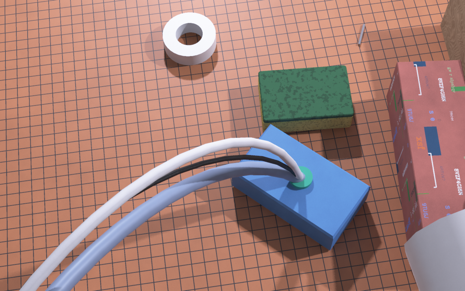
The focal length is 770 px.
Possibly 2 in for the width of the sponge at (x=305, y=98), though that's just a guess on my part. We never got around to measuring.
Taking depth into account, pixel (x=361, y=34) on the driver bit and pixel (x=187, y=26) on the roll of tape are 8.2 in apart.
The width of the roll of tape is 2.4 in.
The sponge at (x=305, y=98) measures 2.8 in across.
